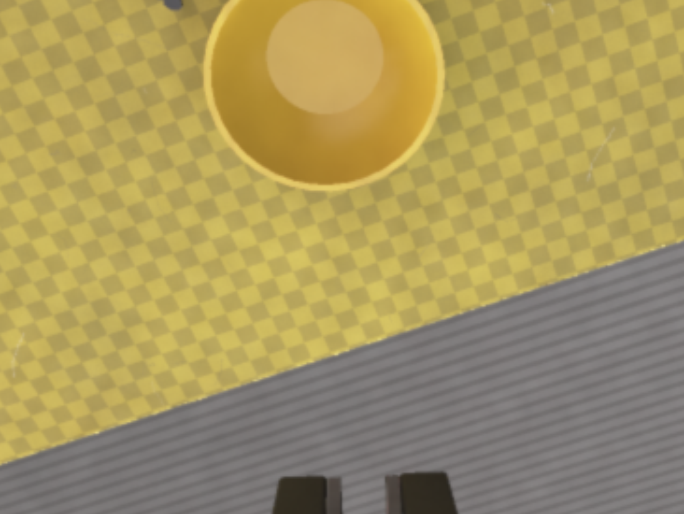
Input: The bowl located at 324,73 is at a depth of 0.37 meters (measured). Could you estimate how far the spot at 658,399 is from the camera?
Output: approx. 1.436 meters
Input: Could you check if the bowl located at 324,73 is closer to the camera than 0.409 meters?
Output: yes
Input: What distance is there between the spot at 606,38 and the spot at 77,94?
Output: approx. 0.215 meters
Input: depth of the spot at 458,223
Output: approx. 0.405 meters
